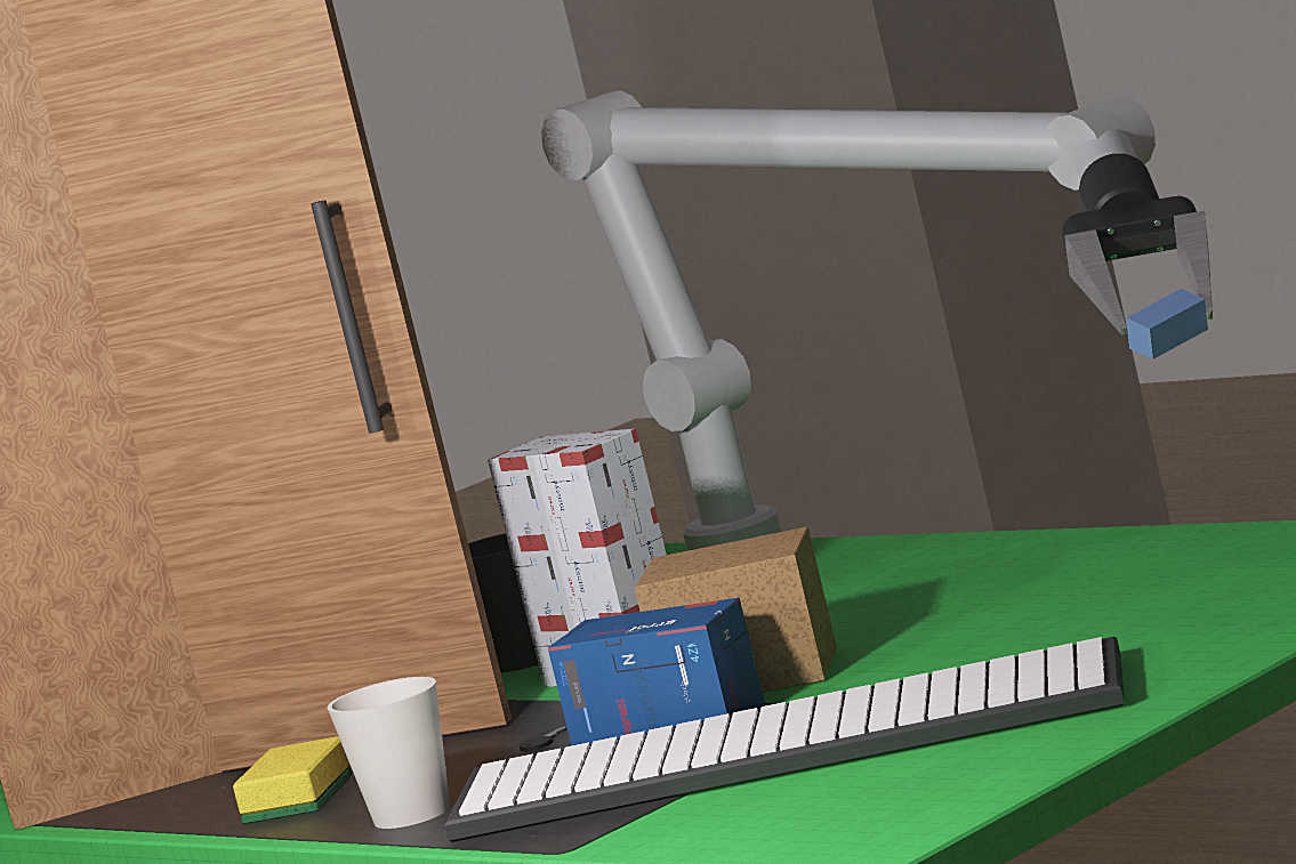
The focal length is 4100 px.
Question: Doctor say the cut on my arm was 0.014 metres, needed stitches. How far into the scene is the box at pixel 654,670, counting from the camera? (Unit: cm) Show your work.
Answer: True span ≈ 13.2 cm
Edges: (557, 688), (750, 648)
Apparent span = √((750 - 557)² + (688 - 648)²) = 197 px
Distance = focal length · true span / apparent span = 4100 · 13.2 / 197 = 274.7 cm
